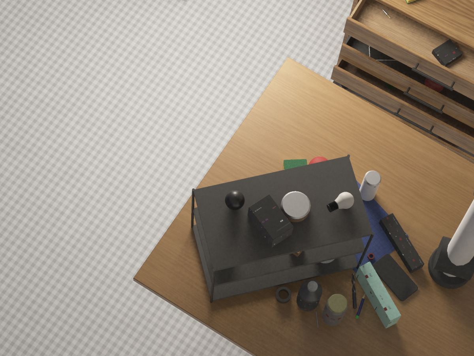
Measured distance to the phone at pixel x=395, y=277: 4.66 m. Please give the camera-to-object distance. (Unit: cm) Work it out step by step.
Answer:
Distance ≈ 466.0 cm (given)
No estimate is needed, so the answer is 466.0 cm.
